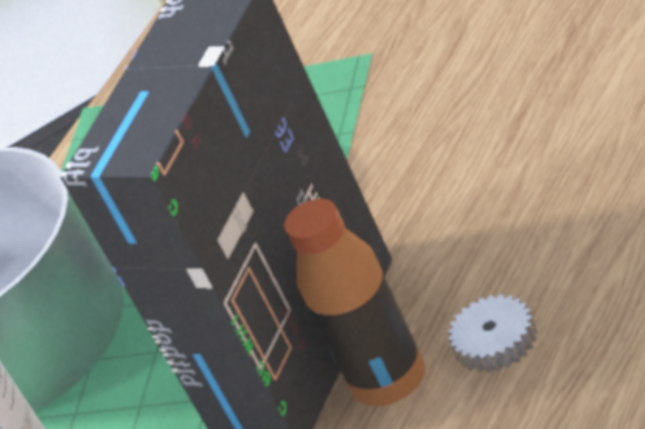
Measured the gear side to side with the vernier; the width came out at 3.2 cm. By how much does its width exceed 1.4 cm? It works out to 1.8 cm.
